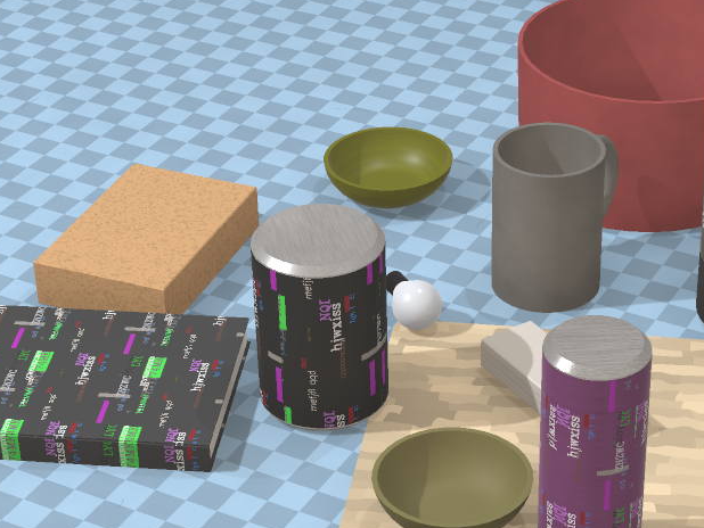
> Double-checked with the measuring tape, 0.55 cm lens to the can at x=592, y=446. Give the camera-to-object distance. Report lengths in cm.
It looks closer to 102.2 cm, so I'd double-check that 0.55 cm.
